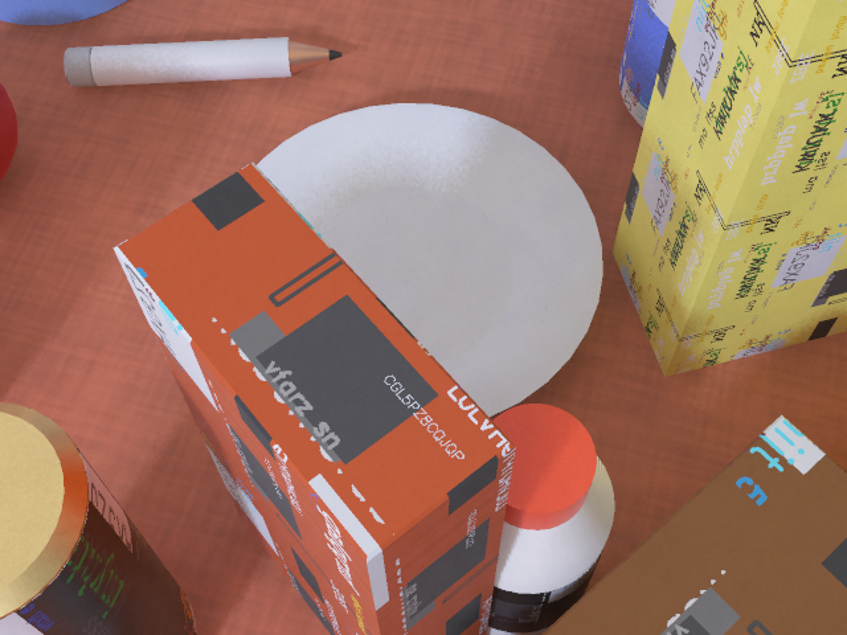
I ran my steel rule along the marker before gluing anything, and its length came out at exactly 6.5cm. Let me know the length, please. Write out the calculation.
Real size ≈ 6.5 cm, as given
No estimate is needed, so the answer is 6.5 cm.
